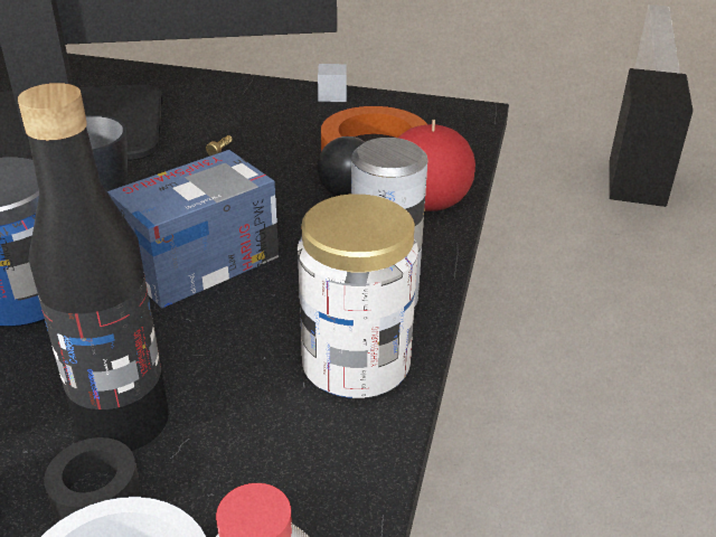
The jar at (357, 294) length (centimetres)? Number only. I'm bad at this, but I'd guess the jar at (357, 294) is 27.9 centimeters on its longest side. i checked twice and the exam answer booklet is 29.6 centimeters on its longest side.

13.7

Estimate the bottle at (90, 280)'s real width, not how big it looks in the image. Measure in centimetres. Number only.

5.7

